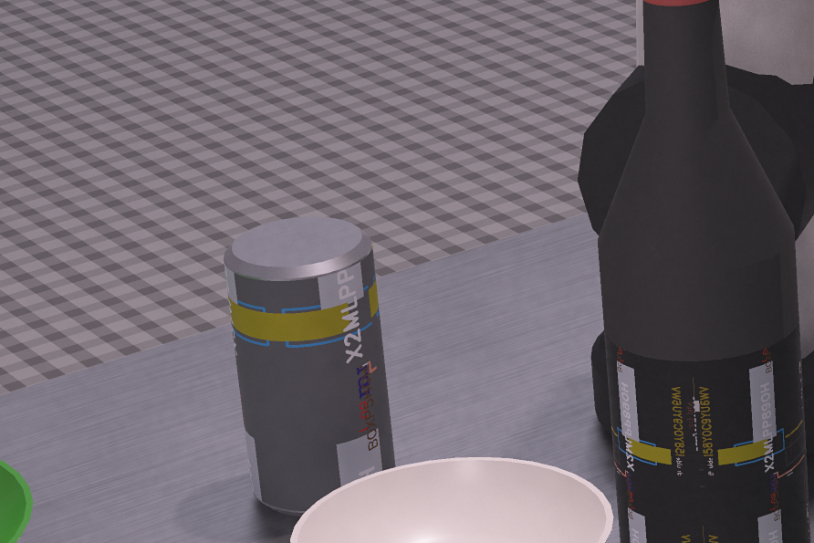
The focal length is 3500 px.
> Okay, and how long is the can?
0.4 feet
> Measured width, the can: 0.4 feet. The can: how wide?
0.4 feet
